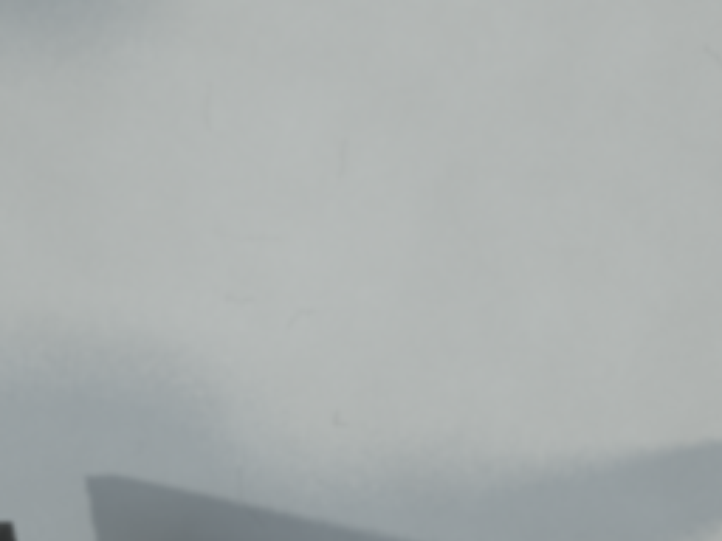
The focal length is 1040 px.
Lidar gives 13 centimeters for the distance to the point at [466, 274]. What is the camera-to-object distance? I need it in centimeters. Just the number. 13
